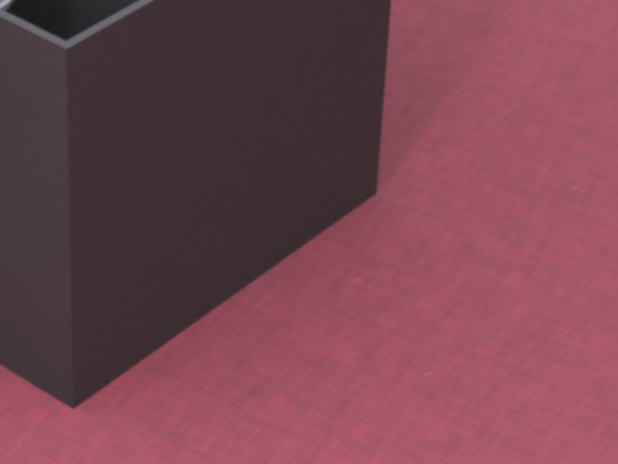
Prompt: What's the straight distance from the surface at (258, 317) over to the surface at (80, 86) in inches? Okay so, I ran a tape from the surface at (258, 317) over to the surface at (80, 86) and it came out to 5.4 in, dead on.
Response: It comes to 5.4 in.

